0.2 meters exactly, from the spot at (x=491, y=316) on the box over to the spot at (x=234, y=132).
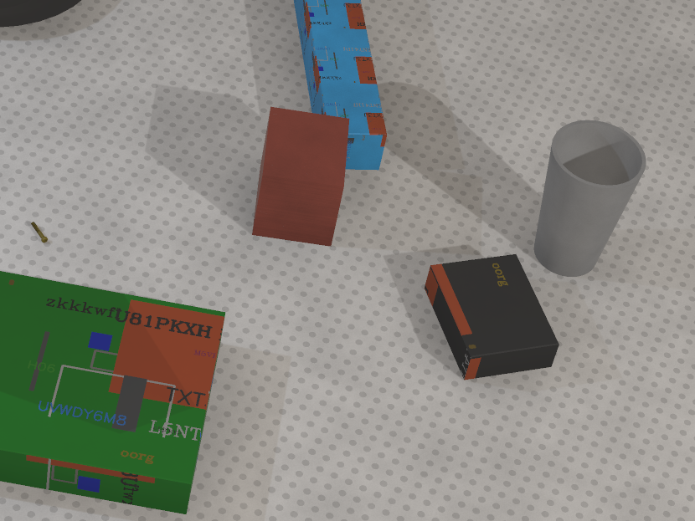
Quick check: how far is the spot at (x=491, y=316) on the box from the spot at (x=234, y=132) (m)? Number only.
0.2
